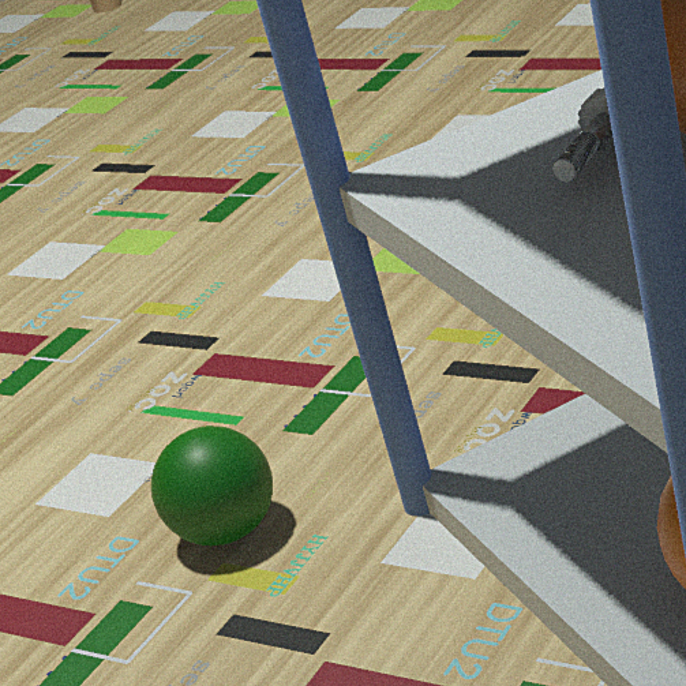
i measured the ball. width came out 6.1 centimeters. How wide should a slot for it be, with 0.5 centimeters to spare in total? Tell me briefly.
It works out to 6.6 centimeters.
